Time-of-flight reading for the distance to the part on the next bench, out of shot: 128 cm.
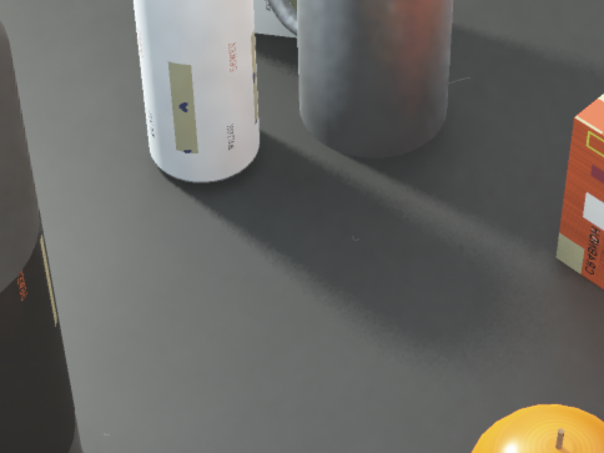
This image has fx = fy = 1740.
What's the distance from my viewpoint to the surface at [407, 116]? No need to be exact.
Roughly 83 cm from the viewpoint.

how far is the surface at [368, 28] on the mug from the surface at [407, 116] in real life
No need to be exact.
~6 cm

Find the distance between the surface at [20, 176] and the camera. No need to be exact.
It's about 57 cm away.

